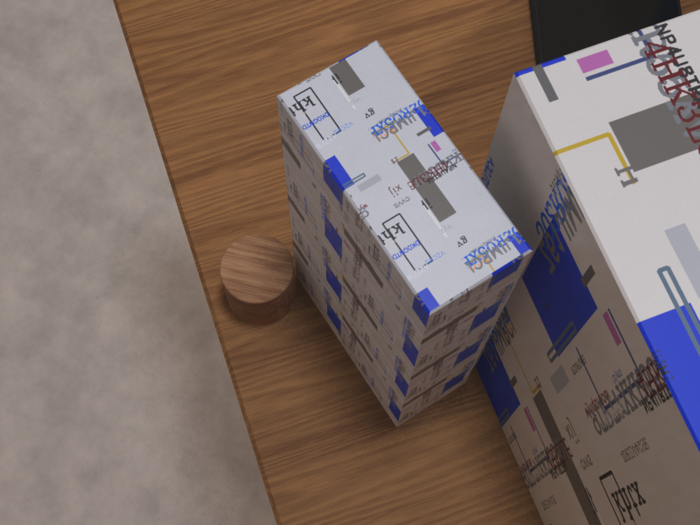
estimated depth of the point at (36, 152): 144.5 centimetres
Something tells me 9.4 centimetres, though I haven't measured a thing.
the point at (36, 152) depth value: 144.5 centimetres
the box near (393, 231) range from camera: 31.8 centimetres
